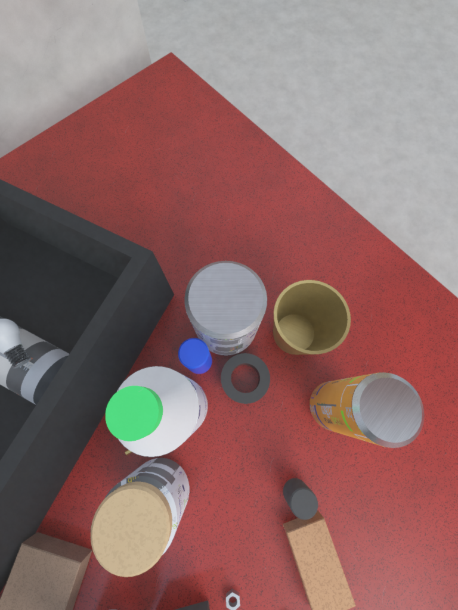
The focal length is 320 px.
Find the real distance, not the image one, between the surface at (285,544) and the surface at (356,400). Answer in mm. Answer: 195 millimeters
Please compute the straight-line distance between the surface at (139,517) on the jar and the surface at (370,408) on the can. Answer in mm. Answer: 186 millimeters
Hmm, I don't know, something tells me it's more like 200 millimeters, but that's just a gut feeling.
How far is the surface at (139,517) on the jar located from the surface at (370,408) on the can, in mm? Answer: 186 millimeters
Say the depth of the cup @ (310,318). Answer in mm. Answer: 376 millimeters
